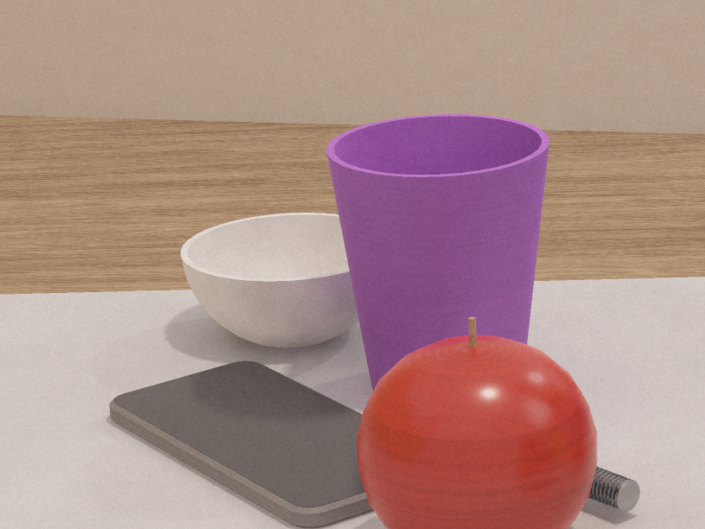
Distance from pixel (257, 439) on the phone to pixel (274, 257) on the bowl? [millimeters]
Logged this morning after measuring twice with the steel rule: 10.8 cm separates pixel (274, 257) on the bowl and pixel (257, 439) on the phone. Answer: I'll go with the given 108 mm.
